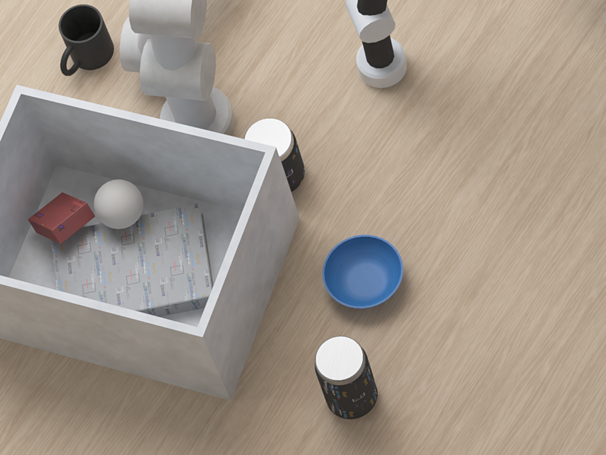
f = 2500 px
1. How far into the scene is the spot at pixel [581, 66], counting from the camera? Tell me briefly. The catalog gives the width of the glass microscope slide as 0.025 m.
The distance from the camera to the spot at pixel [581, 66] is 3.71 m.
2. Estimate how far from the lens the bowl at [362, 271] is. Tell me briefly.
The depth of the bowl at [362, 271] is 3.61 m.
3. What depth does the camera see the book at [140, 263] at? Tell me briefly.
The z-distance from the camera to the book at [140, 263] is 3.63 m.
